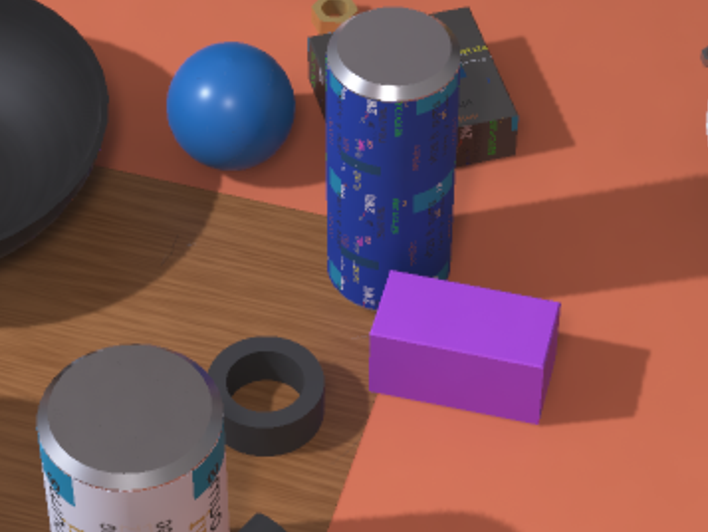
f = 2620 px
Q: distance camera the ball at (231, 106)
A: It's about 113 centimetres away.
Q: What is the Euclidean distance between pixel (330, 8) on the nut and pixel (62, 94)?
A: Close to 14.4 centimetres.
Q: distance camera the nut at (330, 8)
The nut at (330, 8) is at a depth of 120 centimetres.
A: From what you told me, 120 centimetres.
